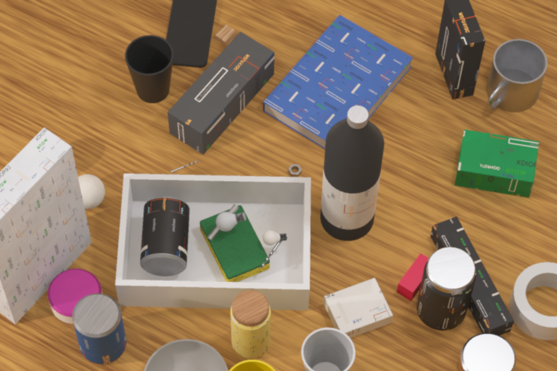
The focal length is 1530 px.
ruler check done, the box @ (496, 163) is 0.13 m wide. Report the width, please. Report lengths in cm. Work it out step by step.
Real size = 13.0 cm (your figure)
No estimate is needed, so the answer is 13.0 cm.
